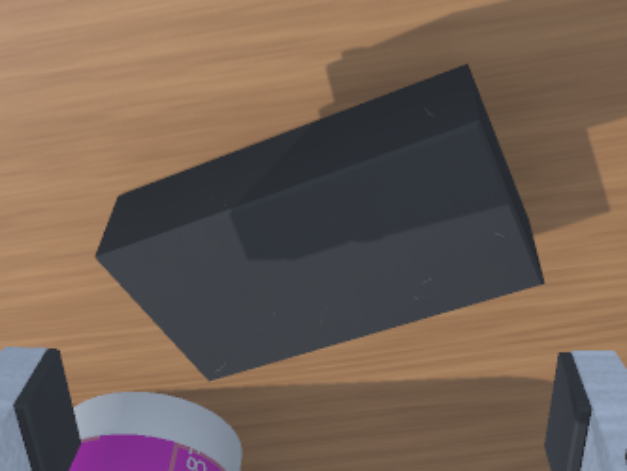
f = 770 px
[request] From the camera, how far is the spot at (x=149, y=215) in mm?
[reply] 171 millimeters from the camera.
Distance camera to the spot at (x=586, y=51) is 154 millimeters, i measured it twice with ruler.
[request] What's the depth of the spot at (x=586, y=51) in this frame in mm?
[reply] That's given as 154 millimeters.
